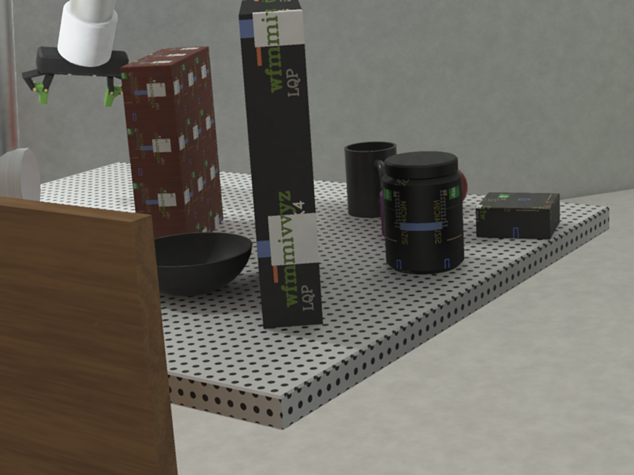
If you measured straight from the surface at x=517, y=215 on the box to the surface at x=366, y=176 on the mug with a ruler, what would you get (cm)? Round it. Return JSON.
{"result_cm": 21}
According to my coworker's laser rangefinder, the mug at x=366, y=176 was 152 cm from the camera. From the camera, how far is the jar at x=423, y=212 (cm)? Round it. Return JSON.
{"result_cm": 126}
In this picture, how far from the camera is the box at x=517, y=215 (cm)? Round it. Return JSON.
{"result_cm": 139}
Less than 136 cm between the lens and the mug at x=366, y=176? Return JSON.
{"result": false}
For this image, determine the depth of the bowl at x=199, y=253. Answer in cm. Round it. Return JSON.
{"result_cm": 134}
